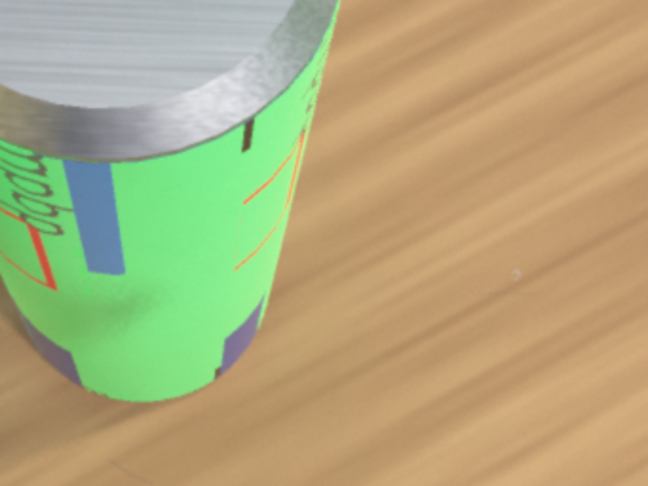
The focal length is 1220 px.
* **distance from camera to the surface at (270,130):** 141 mm
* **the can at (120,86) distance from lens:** 127 mm
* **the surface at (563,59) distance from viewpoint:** 287 mm
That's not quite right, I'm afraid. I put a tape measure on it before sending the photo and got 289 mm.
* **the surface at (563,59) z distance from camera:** 289 mm
